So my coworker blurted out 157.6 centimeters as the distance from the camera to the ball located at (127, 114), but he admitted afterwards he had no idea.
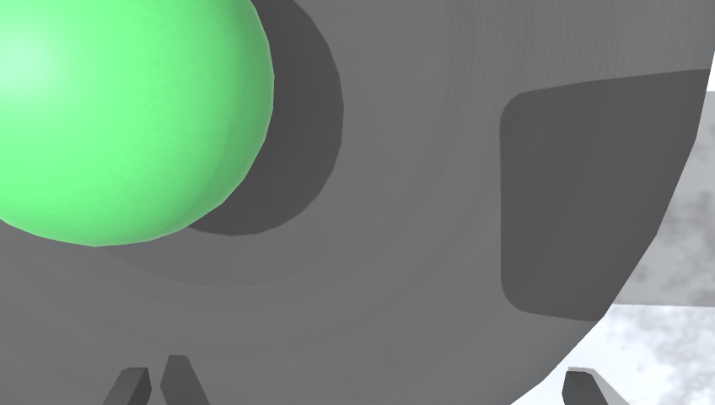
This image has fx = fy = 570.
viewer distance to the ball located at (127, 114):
7.6 centimeters
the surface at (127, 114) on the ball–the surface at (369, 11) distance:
5.8 centimeters
